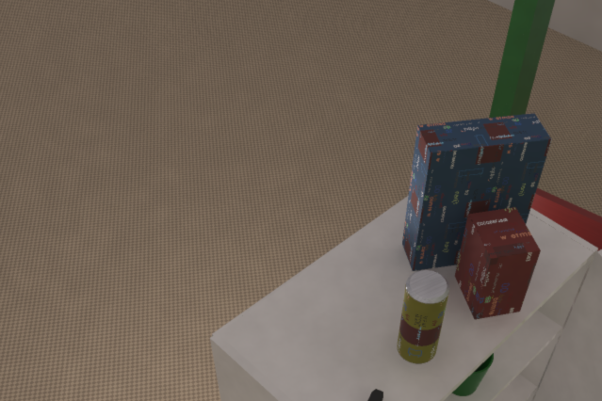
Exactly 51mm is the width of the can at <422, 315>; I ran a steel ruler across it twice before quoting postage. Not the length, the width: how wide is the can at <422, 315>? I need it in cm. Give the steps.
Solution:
Physical size ≈ 5.1 cm (from the question)
No estimate is needed, so the answer is 5.1 cm.
